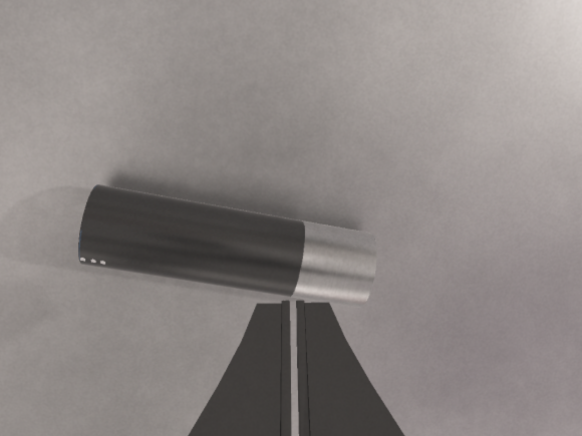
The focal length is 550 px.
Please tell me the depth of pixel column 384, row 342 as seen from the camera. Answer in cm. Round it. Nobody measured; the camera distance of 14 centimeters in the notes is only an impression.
15 centimeters
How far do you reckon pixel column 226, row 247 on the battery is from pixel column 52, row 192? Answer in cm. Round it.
5 centimeters
